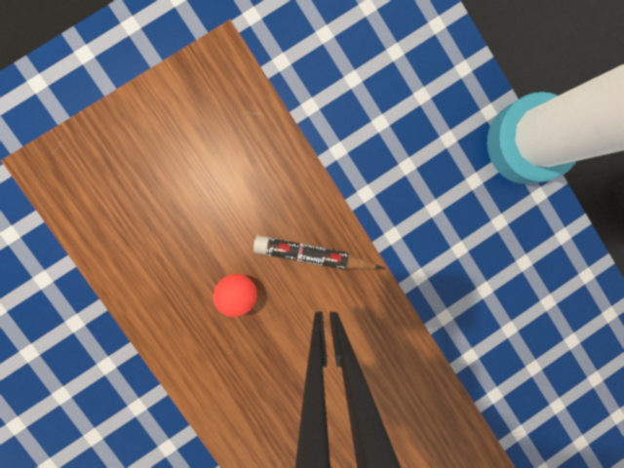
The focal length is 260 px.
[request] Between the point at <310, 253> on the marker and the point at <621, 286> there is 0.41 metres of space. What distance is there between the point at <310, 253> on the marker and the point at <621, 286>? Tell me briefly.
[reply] Based on your figure, 0.41 metres.
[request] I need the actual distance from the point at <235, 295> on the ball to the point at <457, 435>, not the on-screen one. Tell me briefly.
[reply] It comes to 0.334 metres.
